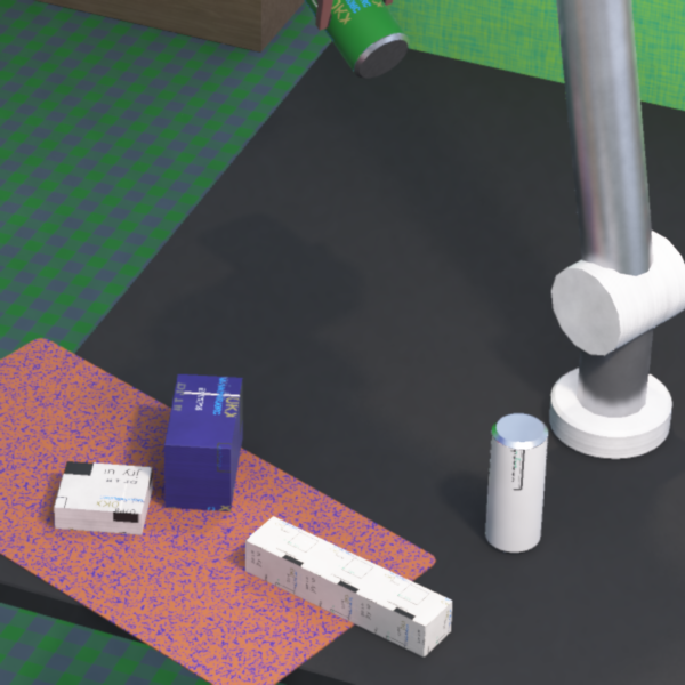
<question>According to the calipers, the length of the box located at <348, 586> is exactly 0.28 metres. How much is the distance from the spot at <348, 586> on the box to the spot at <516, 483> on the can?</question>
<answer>Around 0.25 metres.</answer>
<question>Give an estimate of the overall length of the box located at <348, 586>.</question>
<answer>0.28 metres.</answer>
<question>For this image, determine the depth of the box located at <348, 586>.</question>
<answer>Around 3.76 metres.</answer>
